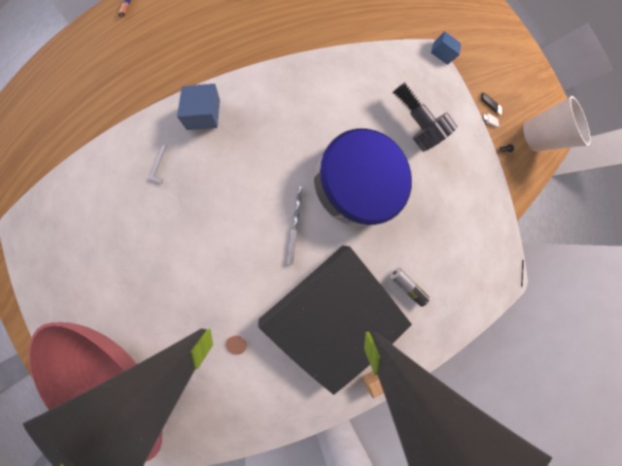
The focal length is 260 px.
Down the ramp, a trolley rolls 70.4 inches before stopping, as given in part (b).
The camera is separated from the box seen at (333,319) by 8.3 inches.
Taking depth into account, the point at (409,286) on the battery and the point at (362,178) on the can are 4.5 inches apart.
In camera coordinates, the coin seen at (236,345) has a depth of 8.5 inches.
